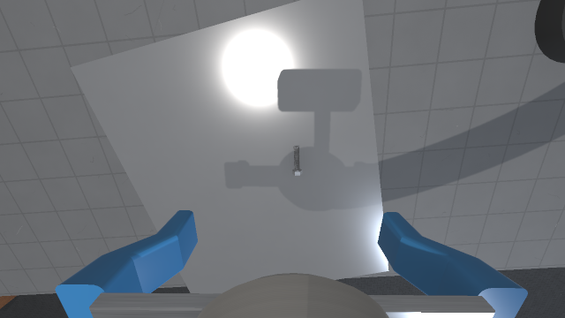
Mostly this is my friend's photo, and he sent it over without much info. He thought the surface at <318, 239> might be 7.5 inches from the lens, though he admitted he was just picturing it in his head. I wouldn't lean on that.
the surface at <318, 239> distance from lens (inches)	10.4
